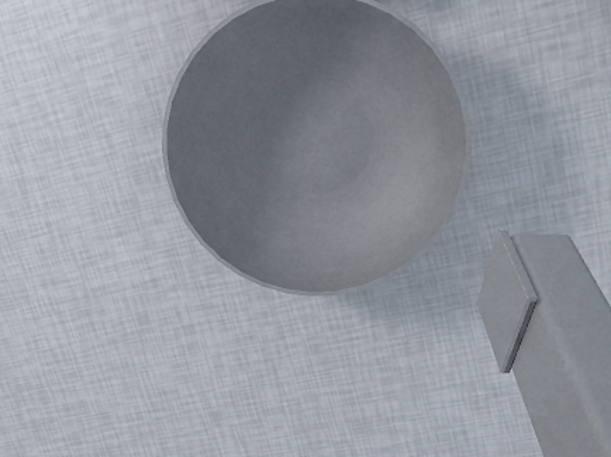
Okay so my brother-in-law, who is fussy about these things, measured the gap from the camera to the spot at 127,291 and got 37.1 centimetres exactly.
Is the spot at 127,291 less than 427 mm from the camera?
Yes

